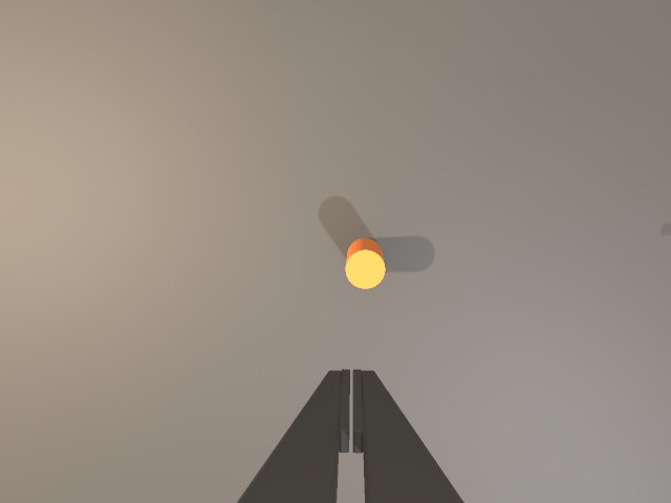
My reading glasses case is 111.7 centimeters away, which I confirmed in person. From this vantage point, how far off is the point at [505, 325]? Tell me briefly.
The camera is 31.3 centimeters from the point at [505, 325].
